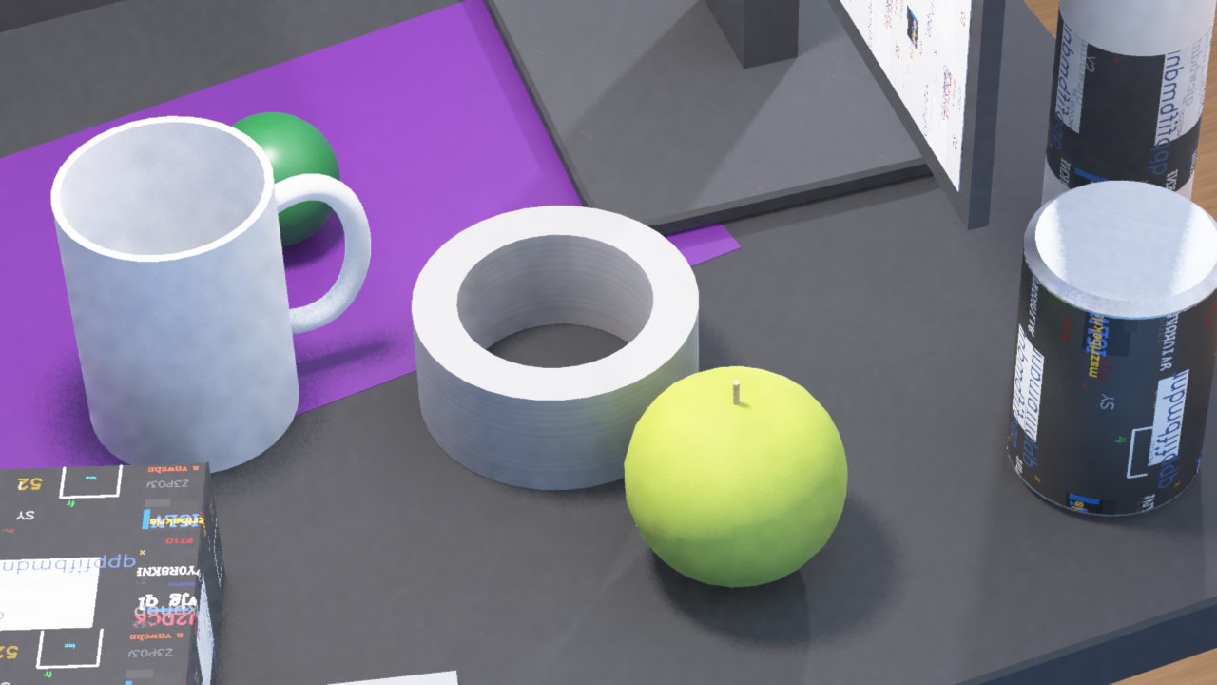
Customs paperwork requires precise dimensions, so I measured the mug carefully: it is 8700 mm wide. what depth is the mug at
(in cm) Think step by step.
8700 mm can't be right, so I'll go by the picture.
Actual span ≈ 11.9 cm
Endpoints: (71, 315), (369, 261)
Span in pixels = √((369 − 71)² + (315 − 261)²) = 303 px
Focal length ≈ 3310 px
Depth = focal length × actual span ÷ span in pixels = 3310 × 11.9 ÷ 303 = 130.0 cm
